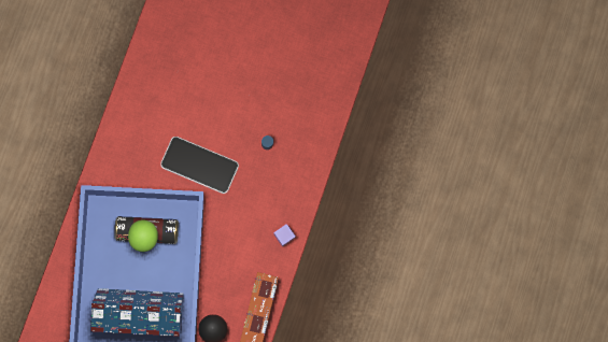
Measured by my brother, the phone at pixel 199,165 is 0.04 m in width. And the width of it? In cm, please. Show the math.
Real span = 4.0 cm (given)
So the width is 4.0 cm.
